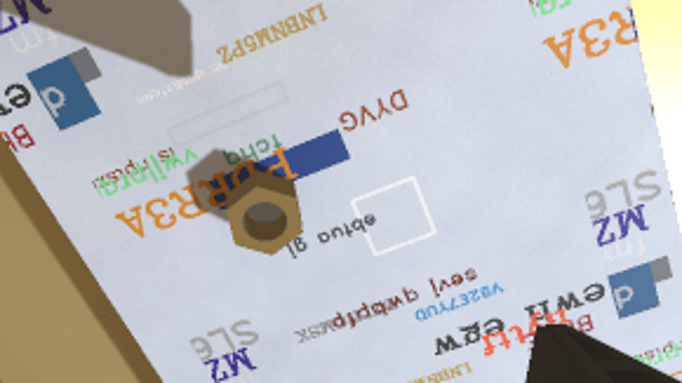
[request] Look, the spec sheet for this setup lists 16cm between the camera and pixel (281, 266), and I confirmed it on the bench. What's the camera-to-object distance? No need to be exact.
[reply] 16cm
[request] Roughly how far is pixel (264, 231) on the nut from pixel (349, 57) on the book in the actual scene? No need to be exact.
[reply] 4cm
